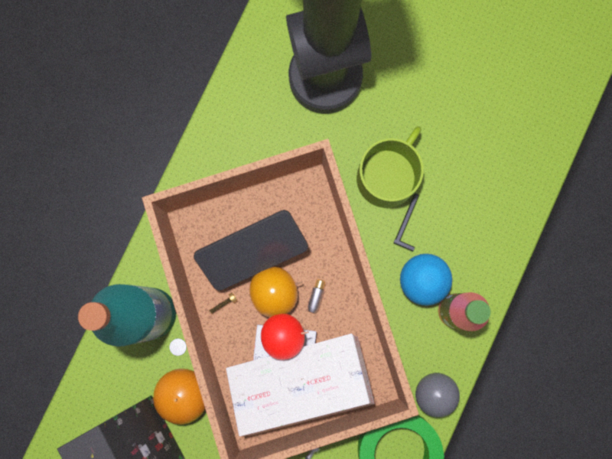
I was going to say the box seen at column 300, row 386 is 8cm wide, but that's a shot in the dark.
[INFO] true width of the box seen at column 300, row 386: 8.3cm
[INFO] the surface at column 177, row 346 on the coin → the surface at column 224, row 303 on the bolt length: 9.4cm
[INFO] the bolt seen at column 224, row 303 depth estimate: 109.7cm
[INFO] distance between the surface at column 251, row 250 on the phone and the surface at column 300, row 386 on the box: 19.6cm
